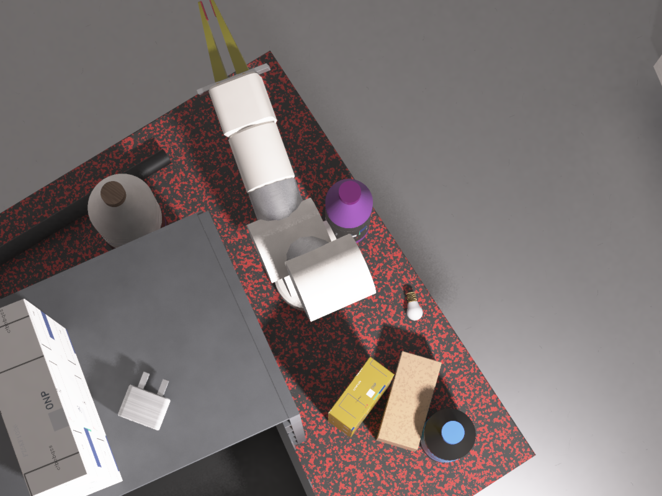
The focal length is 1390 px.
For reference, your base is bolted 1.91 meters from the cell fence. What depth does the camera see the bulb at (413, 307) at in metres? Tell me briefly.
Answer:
The camera is 2 meters from the bulb at (413, 307).
